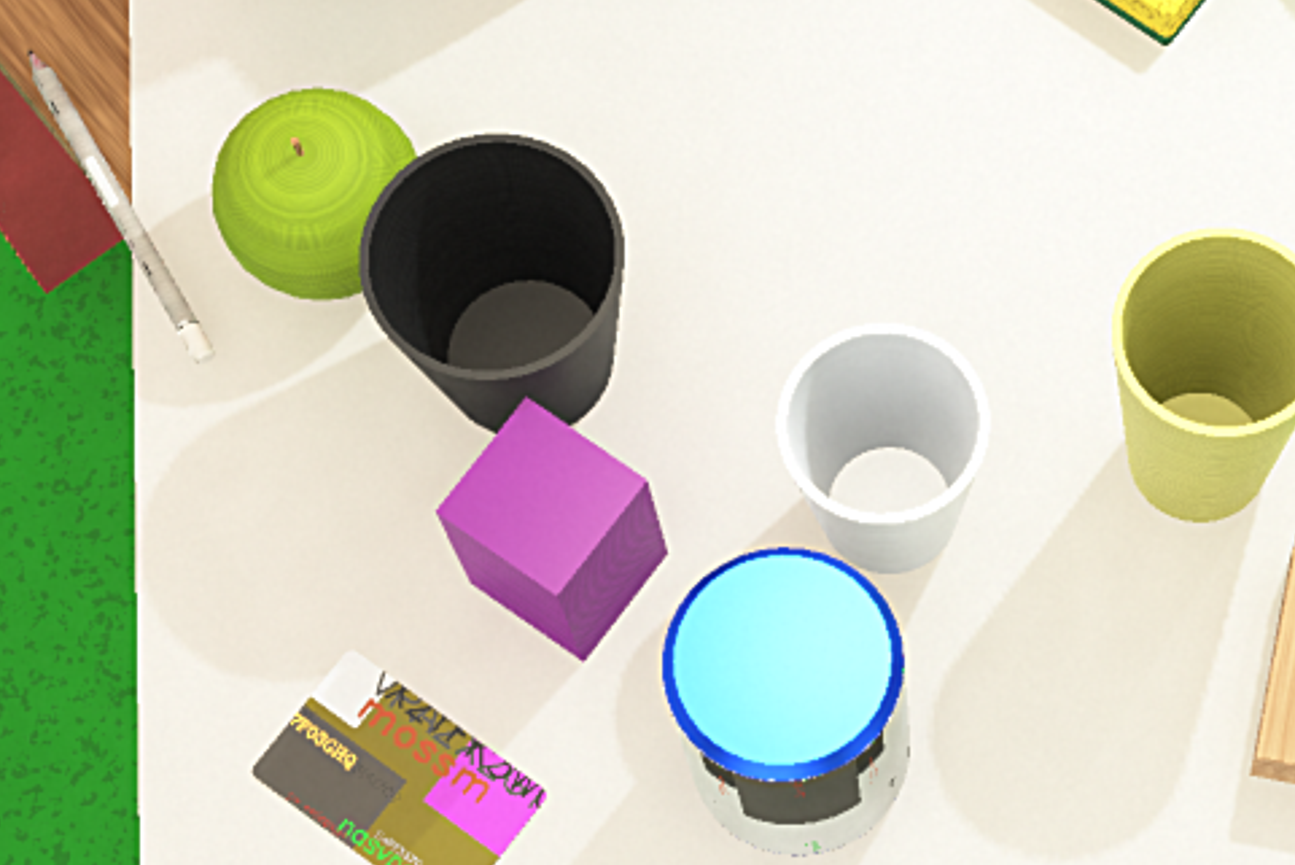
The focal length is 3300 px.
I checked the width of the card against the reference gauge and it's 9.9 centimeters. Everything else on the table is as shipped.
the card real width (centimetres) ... 9.9
